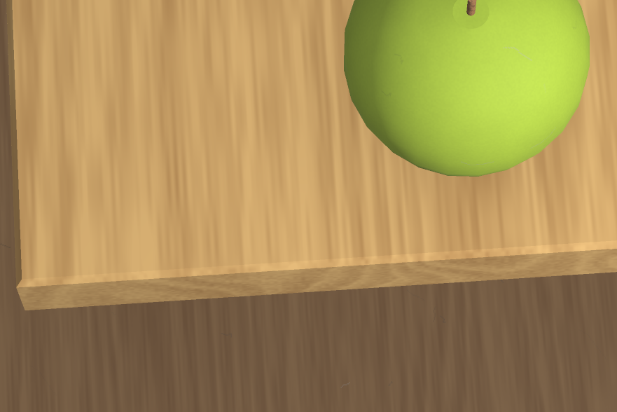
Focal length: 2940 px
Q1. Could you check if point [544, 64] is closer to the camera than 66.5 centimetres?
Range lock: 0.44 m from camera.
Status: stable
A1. yes

